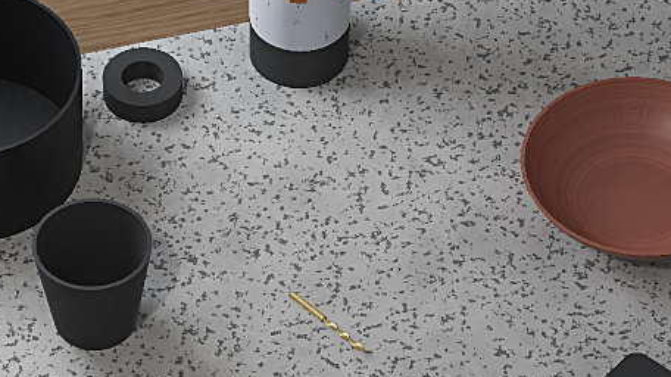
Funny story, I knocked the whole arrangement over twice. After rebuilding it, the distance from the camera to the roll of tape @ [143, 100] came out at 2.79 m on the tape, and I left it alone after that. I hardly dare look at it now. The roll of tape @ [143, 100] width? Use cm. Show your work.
Depth = 279.0 cm (given)
Opposite edges: (103, 85), (181, 85)
Span in pixels = 181 - 103 = 78 px
Focal length ≈ 3290 px
Actual span = depth × span in pixels / focal length = 279.0 × 78 / 3290 = 6.6 cm
